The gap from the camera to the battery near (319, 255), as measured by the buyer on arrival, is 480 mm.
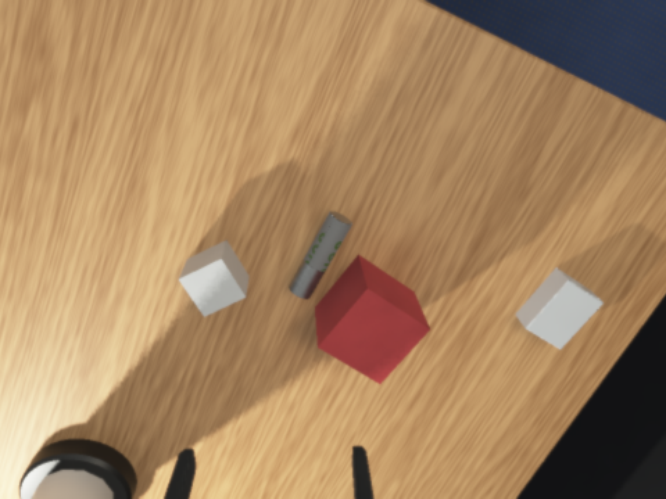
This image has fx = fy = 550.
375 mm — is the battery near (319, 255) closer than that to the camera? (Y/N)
N
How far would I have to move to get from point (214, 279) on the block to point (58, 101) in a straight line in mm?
I get 185 mm.
